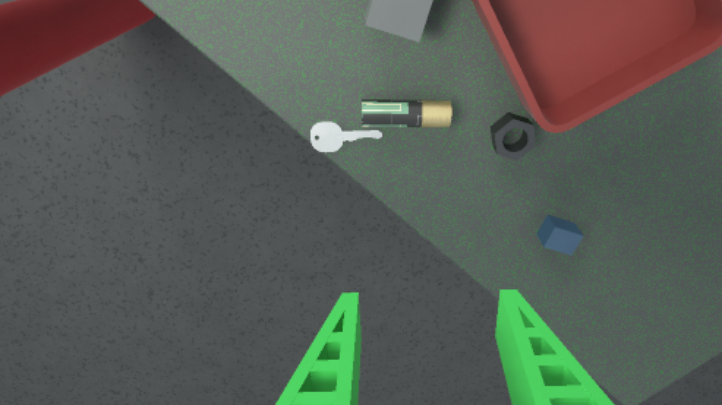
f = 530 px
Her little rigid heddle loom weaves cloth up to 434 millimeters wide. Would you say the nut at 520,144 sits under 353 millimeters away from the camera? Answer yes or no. No.
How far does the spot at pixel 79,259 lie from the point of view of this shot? Around 1352 millimeters.
